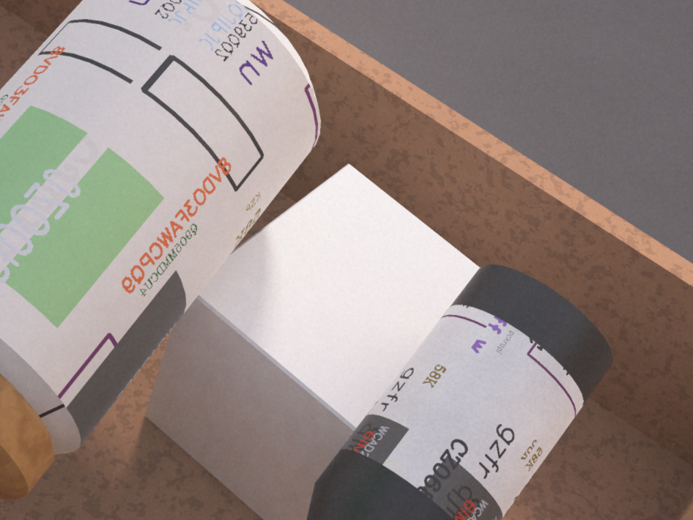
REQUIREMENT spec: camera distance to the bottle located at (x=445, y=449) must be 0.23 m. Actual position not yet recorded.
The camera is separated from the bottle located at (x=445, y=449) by 0.413 m.
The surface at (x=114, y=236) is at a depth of 0.404 m.
